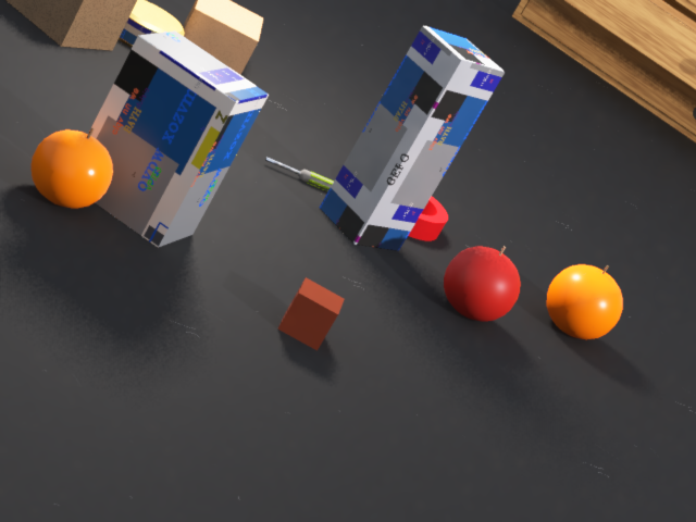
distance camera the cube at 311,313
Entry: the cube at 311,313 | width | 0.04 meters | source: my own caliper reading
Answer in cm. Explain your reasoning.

True size = 4.0 cm (as stated)
Endpoints: (291, 303), (330, 324)
Size in the image = sqrt((330 - 291)^2 + (324 - 303)^2) = 44 px
Focal length: about 1700 px
Depth = focal length * true size / size in the image = 1700 * 4.0 / 44 = 154.5 cm
